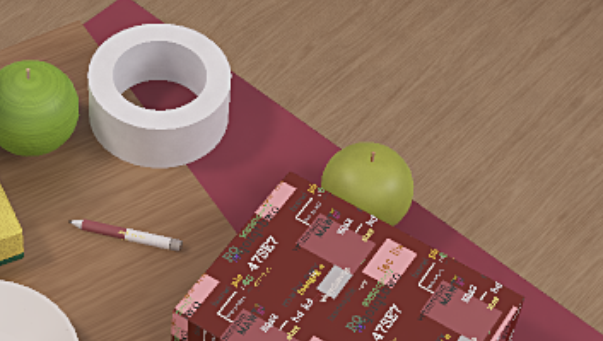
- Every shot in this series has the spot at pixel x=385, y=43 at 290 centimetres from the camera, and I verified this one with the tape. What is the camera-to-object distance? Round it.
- The camera is 290 centimetres from the spot at pixel x=385, y=43.
